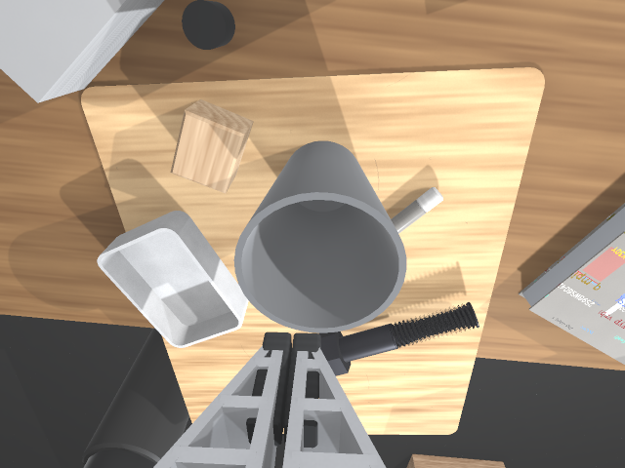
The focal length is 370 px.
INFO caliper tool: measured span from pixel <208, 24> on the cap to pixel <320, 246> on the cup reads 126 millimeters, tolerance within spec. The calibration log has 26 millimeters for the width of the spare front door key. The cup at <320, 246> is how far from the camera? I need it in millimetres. 216 millimeters
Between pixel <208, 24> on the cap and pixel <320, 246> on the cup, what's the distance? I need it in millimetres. 126 millimeters
